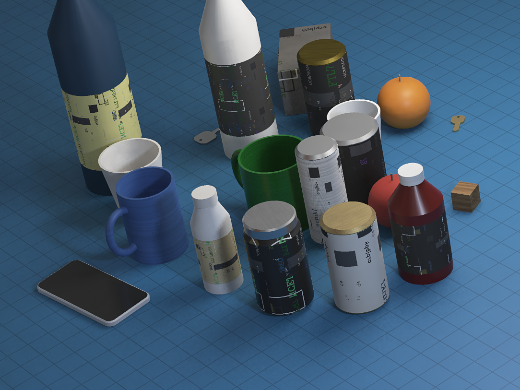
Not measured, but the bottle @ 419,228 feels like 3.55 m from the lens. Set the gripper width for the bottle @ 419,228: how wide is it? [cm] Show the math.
Distance ≈ 258.1 cm
Edges: (391, 228), (446, 219)
Span in pixels = √((446 − 391)² + (228 − 219)²) = 56 px
Focal length ≈ 2190 px
Actual span = distance × span in pixels / focal length = 258.1 × 56 / 2190 = 6.6 cm
